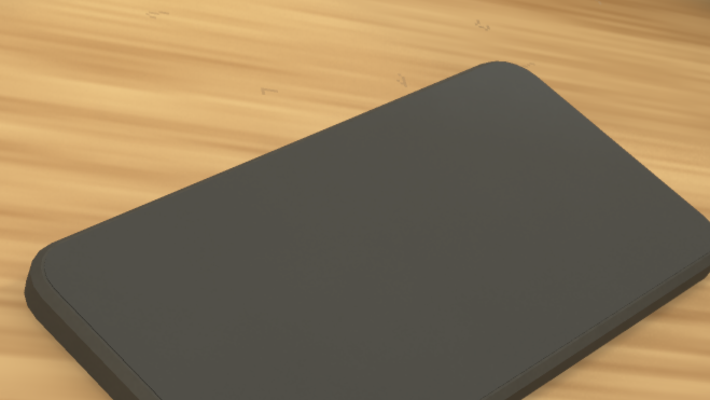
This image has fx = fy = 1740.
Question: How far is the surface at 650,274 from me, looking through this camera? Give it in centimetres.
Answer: 35.1

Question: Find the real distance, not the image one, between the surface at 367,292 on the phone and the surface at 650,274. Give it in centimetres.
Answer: 6.6

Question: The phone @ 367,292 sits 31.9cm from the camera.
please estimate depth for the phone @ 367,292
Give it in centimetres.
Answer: 31.9

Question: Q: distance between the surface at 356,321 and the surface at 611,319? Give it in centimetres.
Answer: 5.5

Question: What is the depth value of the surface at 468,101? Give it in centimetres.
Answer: 37.4

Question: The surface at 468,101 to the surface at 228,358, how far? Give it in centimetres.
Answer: 10.3

